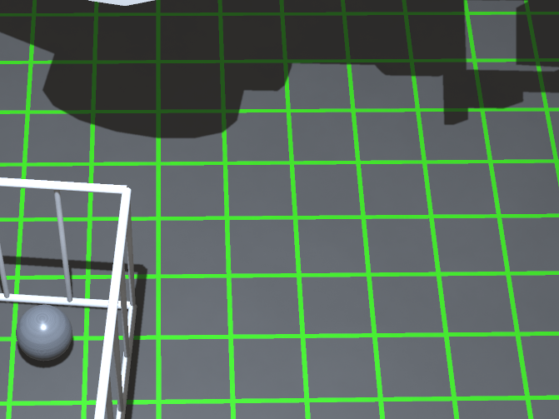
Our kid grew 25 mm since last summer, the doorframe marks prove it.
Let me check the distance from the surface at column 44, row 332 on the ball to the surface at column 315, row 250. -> ~237 mm
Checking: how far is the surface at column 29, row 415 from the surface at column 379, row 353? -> ~273 mm
